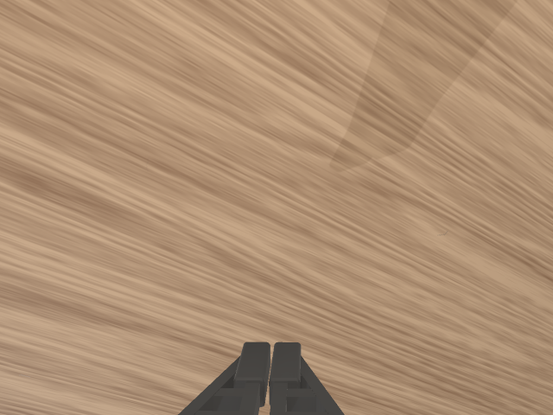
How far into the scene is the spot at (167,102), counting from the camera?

12.4 cm

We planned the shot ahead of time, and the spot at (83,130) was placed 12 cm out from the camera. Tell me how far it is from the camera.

12 cm

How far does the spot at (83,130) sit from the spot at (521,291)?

14.7 cm

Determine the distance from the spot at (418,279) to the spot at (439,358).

4.2 cm

